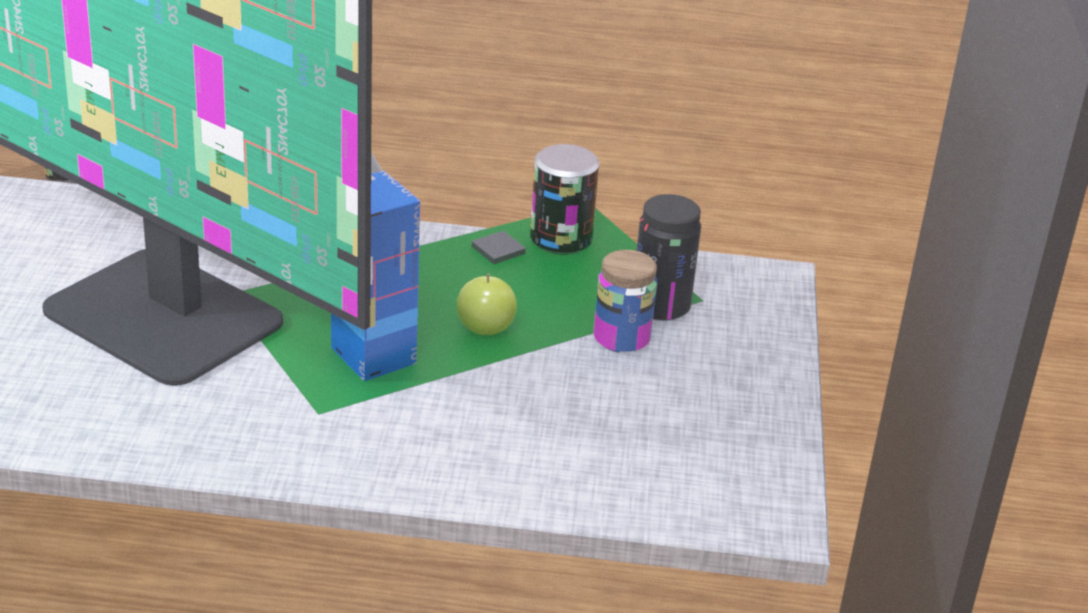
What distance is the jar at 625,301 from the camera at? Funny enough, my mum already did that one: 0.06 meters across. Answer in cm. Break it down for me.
Physical size = 6.0 cm (given)
Opposite edges: (597, 298), (654, 304)
Size in pixels = sqrt((654 - 597)^2 + (304 - 298)^2) = 57 px
Focal length: about 1720 px
Depth = focal length * physical size / size in pixels = 1720 * 6.0 / 57 = 181.1 cm
